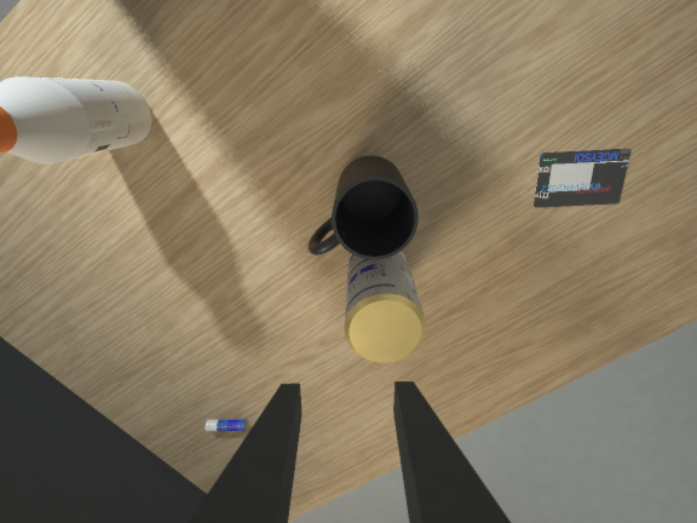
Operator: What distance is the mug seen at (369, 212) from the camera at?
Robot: 0.394 m
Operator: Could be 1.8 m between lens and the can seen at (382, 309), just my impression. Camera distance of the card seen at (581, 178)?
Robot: 0.379 m
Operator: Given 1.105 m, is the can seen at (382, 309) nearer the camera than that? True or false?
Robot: true
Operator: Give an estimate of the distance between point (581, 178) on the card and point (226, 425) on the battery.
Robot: 0.496 m
